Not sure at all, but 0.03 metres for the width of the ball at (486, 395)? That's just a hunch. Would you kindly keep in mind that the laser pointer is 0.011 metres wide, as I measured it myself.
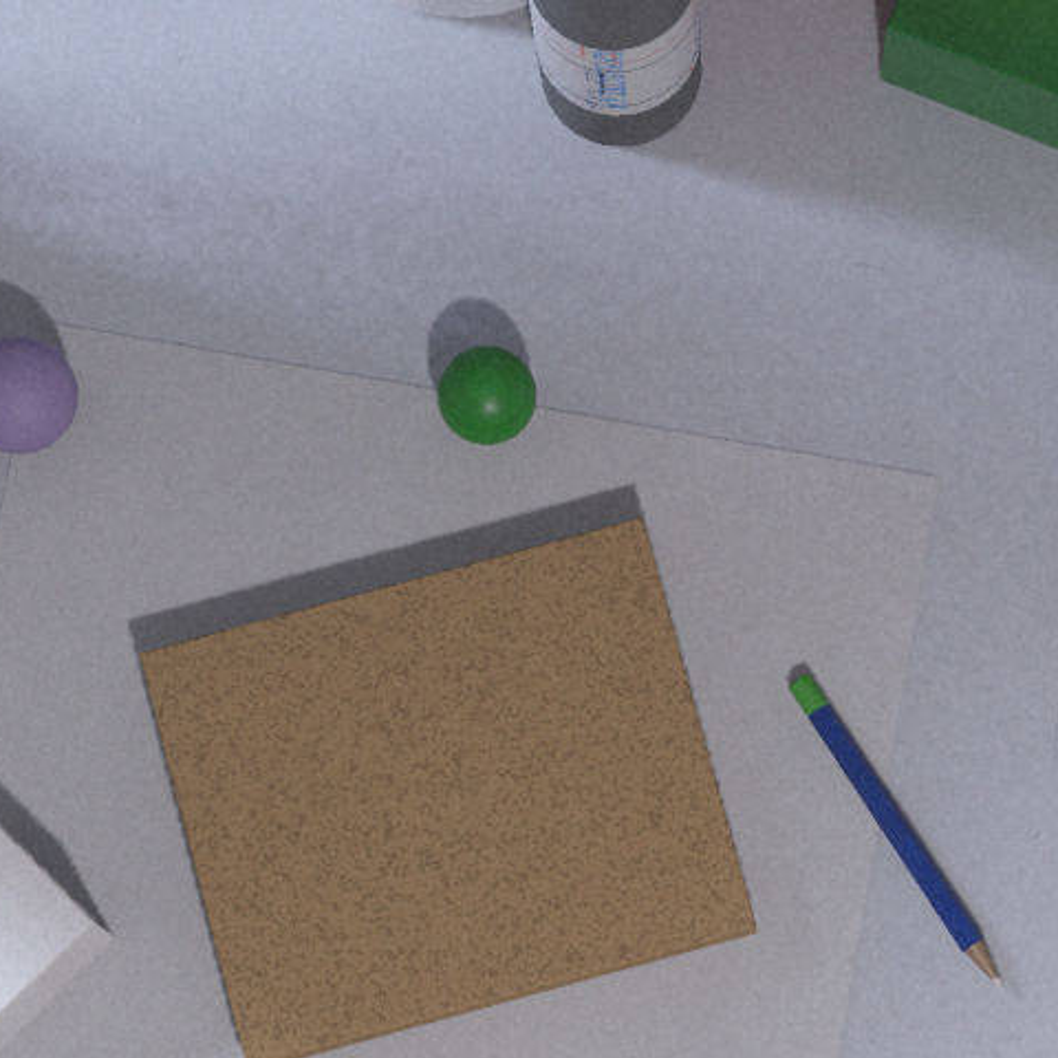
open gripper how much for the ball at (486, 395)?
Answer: 0.04 metres.
